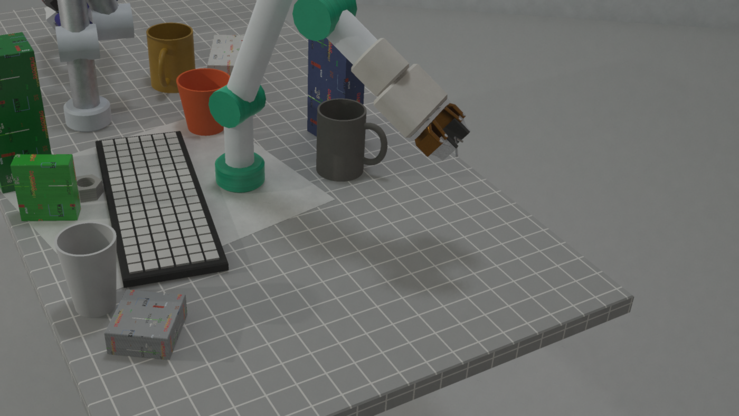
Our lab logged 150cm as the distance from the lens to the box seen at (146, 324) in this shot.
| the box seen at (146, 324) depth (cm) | 150 |
